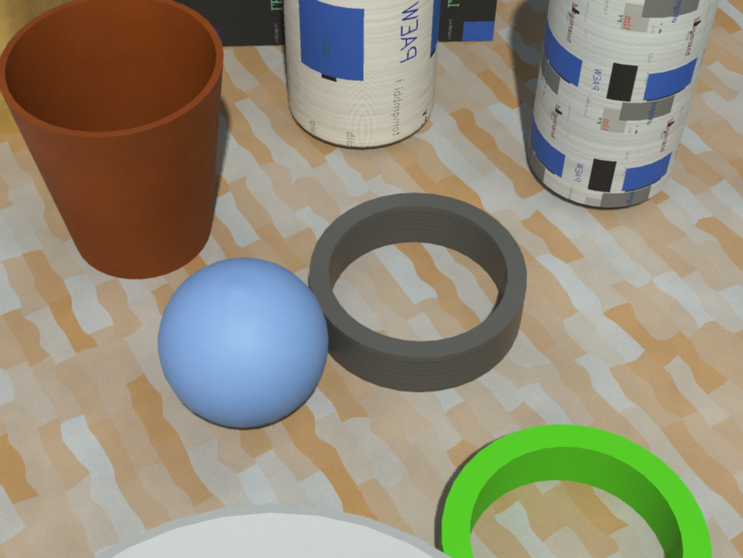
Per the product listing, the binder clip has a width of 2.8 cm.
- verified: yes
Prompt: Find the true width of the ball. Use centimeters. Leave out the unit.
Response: 6.5

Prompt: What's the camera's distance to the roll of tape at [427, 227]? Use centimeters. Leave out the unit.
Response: 55.4

